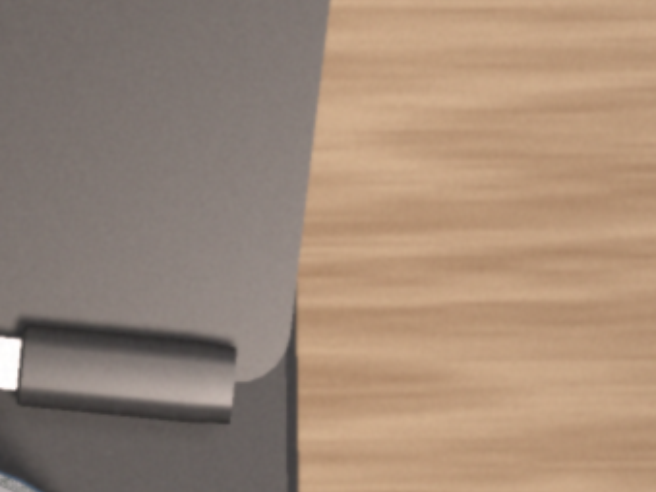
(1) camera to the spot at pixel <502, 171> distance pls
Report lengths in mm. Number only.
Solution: 1748
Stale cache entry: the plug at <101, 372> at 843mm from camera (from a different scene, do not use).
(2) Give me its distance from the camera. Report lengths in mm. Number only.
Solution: 875
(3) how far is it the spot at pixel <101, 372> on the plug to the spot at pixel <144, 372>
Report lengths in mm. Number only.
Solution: 7
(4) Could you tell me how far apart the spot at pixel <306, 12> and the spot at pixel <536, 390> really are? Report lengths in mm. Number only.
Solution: 866
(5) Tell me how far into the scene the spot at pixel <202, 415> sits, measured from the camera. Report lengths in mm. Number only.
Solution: 876
